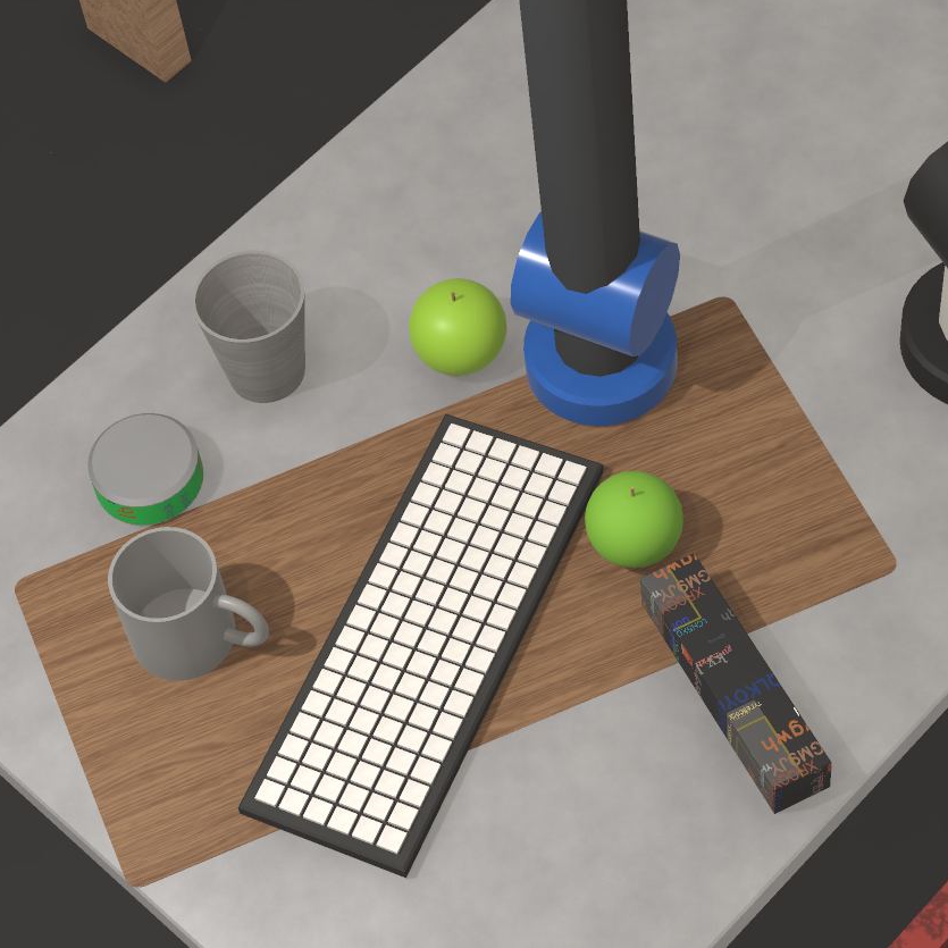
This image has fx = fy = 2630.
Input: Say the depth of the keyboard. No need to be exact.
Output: 1.9 m
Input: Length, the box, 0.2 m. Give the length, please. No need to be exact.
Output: 0.2 m
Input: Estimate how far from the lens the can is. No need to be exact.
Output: 2 m
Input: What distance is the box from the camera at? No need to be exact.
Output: 1.9 m
